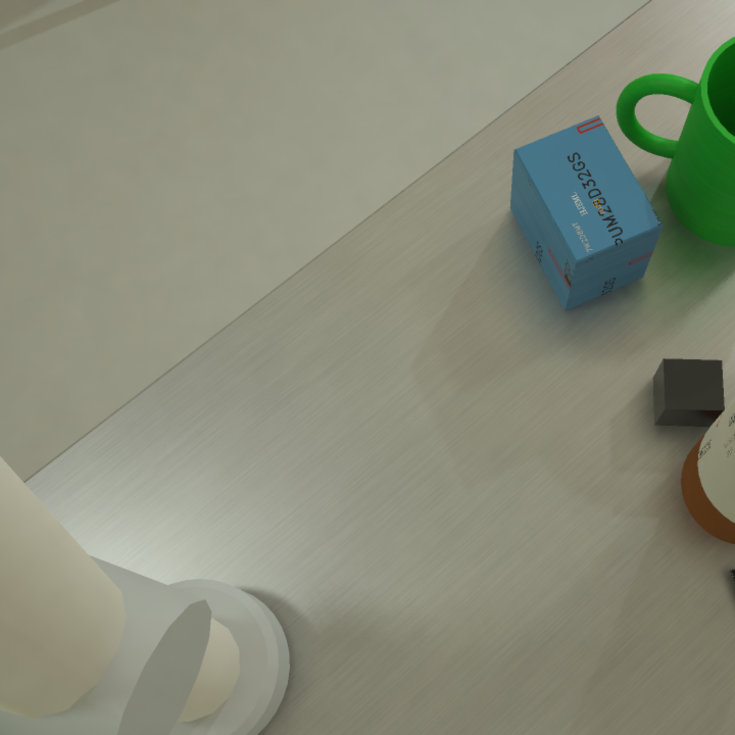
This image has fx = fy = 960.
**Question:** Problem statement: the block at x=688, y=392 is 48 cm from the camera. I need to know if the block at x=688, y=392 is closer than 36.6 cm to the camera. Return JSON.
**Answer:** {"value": false}

